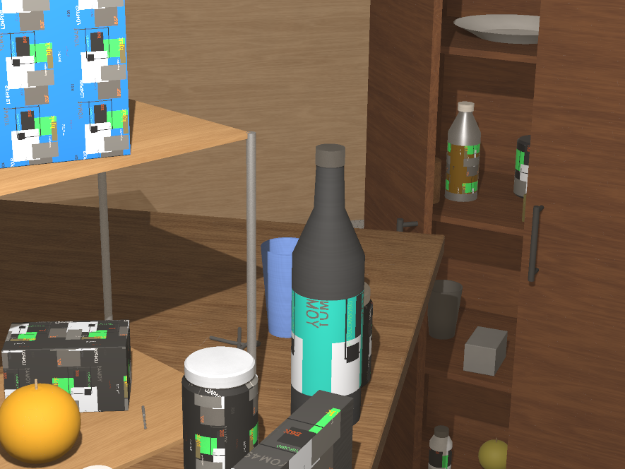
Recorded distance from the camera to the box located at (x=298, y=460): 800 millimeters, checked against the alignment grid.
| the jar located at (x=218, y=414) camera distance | 852 millimeters. |
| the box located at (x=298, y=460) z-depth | 800 millimeters. |
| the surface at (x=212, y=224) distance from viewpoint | 1444 millimeters. |
